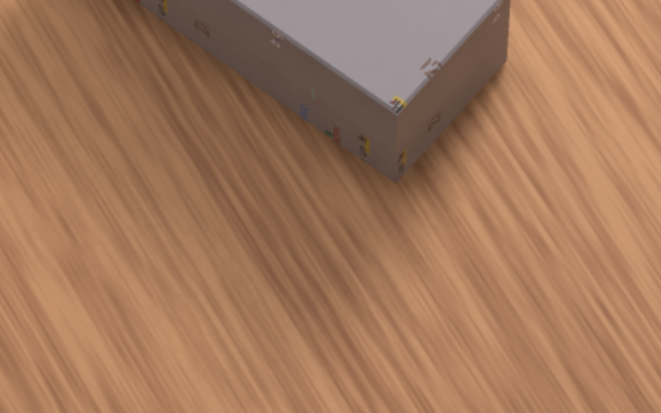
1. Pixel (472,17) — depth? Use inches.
46.1 inches
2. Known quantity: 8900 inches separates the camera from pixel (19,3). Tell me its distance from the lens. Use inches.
8900 inches can't be right. It looks like about 47.9 inches.
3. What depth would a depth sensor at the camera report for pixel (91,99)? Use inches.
47.4 inches
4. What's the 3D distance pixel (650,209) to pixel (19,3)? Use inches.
7 inches
